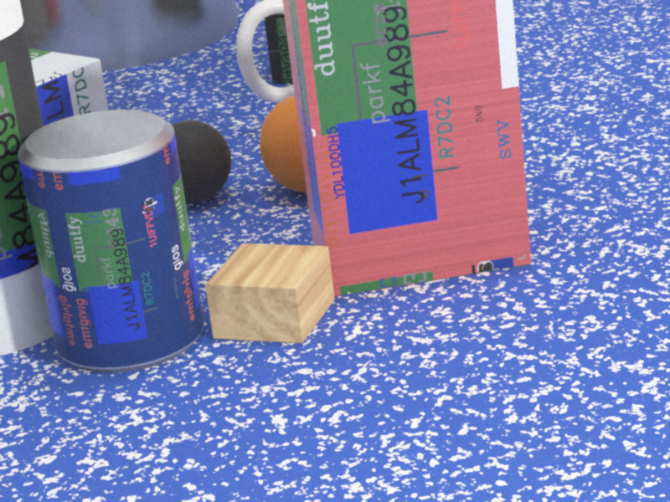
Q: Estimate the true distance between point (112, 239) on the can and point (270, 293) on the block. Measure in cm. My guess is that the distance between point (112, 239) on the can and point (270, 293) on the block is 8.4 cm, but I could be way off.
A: 8.2
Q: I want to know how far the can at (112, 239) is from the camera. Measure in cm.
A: 80.6
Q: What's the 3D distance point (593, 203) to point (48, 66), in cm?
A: 35.1
